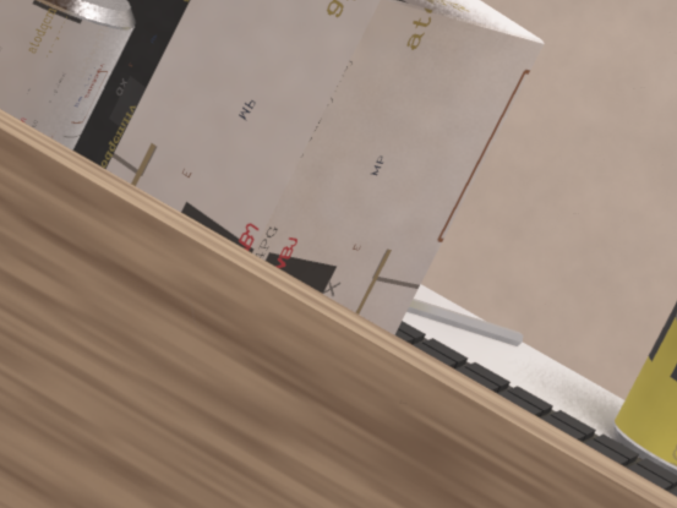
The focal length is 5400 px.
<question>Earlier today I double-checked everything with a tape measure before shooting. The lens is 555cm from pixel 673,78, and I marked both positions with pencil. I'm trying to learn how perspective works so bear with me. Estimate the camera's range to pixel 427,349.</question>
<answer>That's 248cm.</answer>
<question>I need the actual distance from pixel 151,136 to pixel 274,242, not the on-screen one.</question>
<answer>7cm</answer>
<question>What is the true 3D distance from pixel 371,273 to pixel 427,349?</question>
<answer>Straight line: 33cm.</answer>
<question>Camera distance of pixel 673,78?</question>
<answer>It's 555cm away.</answer>
